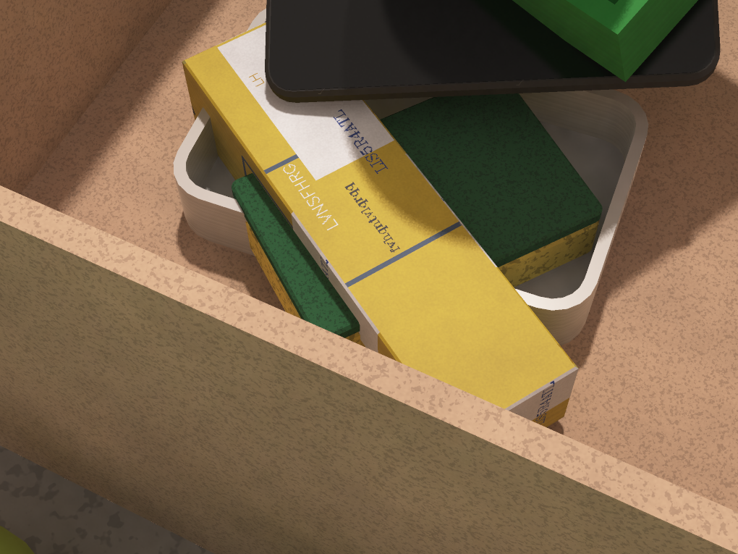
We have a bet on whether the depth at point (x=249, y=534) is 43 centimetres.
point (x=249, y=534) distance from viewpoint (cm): 33.4
